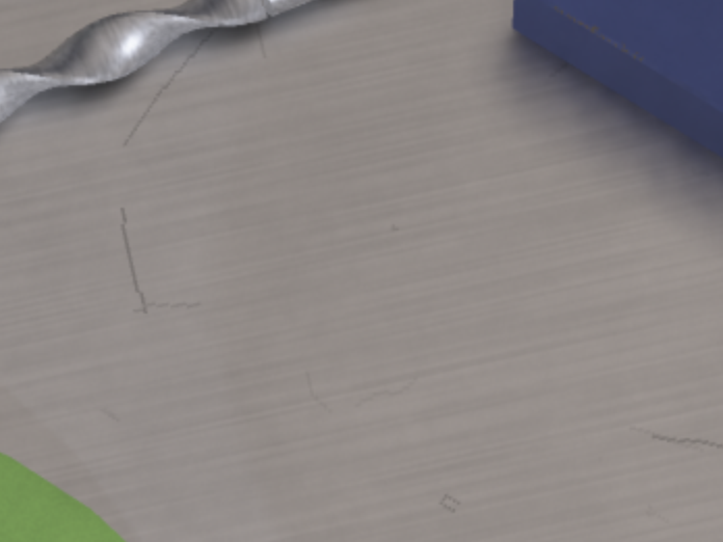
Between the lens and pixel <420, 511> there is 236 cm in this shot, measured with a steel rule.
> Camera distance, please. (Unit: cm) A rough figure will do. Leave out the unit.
236
